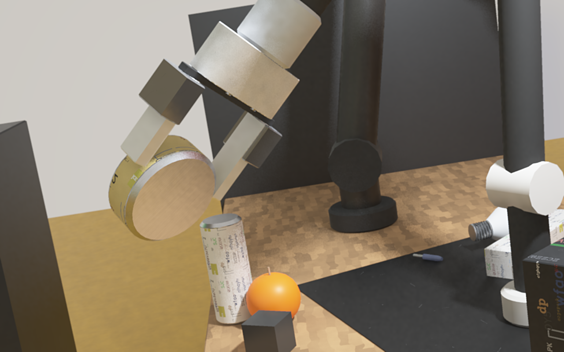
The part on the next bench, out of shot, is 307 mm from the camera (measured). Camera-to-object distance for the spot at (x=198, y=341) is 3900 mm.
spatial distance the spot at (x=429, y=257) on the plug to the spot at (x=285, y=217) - 534 mm
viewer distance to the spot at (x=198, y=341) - 3900 mm
